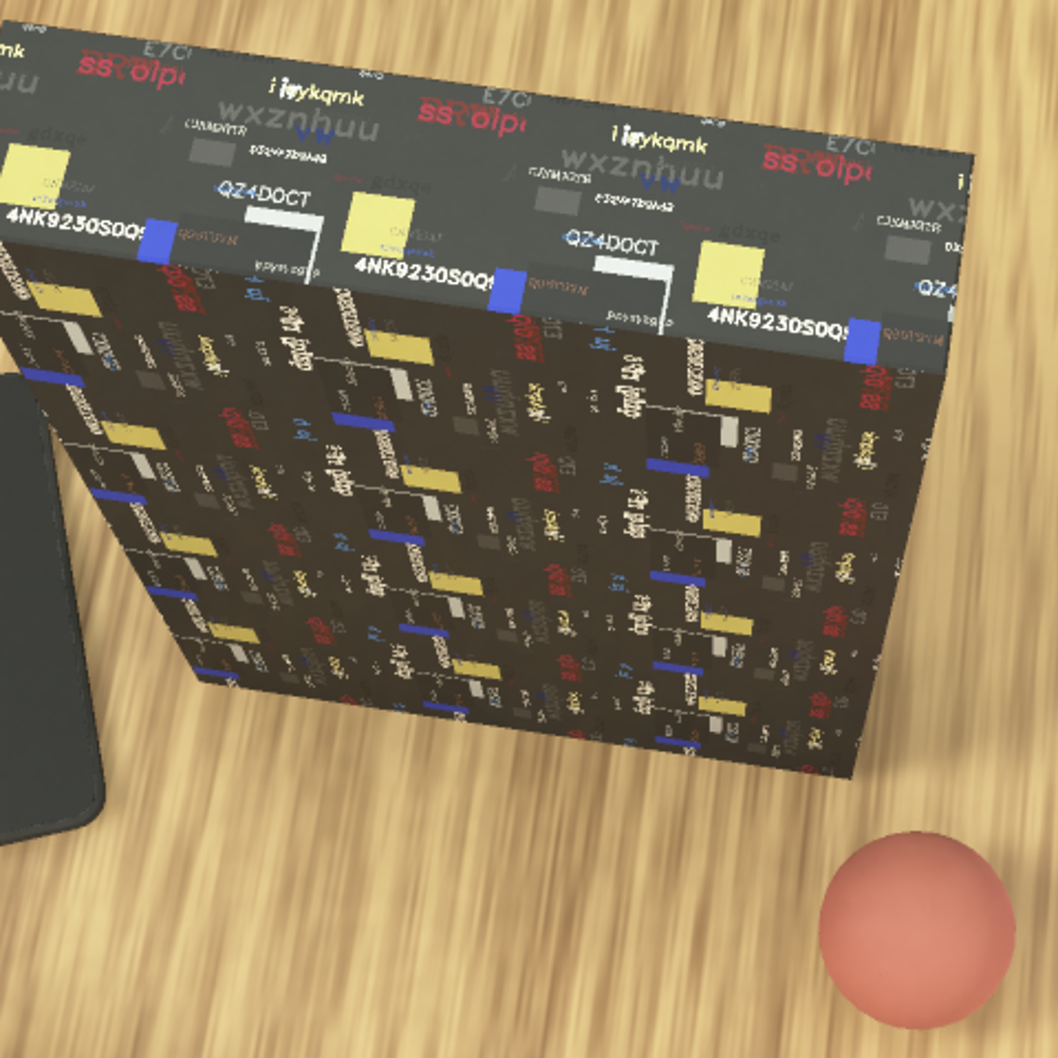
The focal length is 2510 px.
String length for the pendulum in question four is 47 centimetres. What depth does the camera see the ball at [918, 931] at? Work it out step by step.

Physical span ≈ 5.6 cm
Endpoints: (818, 930), (1015, 930)
Span in the image = 1015 − 818 = 197 px
Depth = focal length × physical span ÷ span in the image = 2510 × 5.6 ÷ 197 = 71.4 cm
